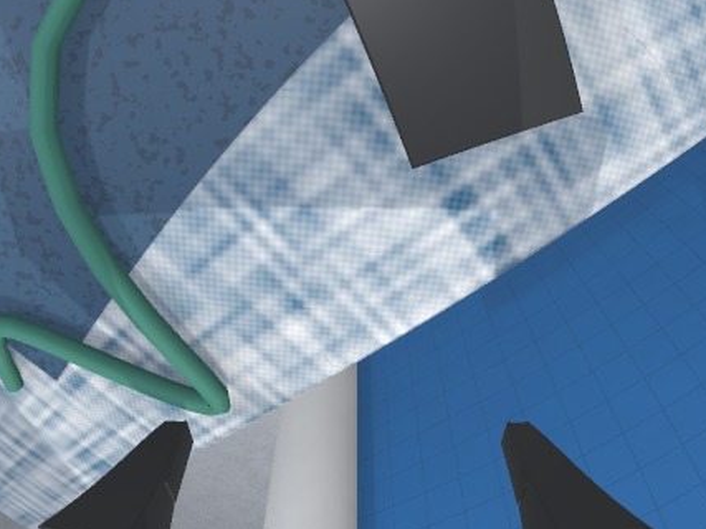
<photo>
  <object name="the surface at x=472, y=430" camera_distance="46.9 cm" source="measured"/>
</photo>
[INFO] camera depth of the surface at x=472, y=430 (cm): 46.9
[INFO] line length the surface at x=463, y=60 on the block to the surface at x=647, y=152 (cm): 6.3
